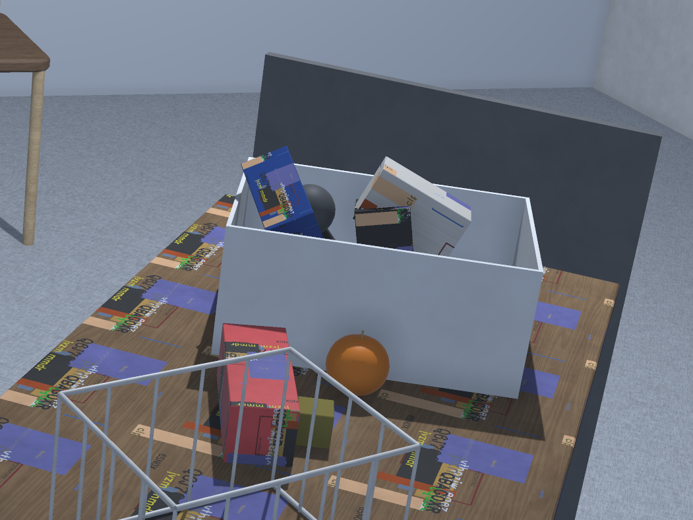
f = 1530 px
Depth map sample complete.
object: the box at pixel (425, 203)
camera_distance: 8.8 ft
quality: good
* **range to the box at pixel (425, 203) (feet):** 8.8
